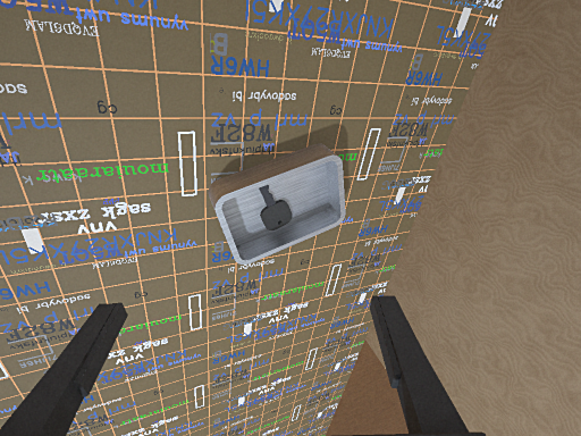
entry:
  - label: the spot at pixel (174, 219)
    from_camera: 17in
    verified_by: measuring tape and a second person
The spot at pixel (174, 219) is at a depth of 17in.
